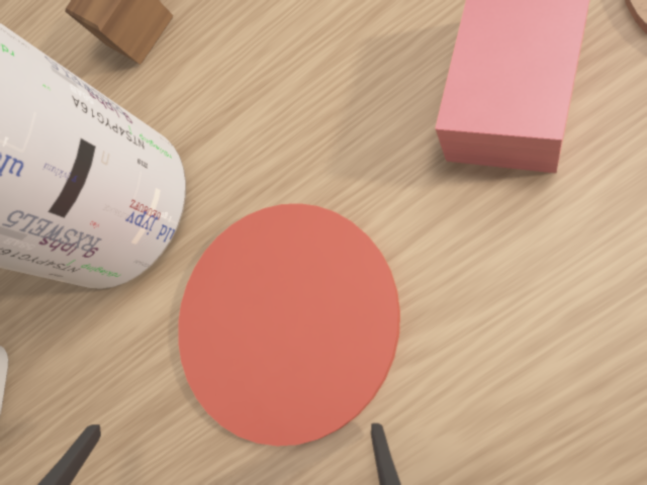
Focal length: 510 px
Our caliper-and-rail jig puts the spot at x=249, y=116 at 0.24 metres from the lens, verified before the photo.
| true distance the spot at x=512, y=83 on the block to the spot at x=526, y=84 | 0.004 metres |
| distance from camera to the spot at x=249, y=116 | 0.24 metres |
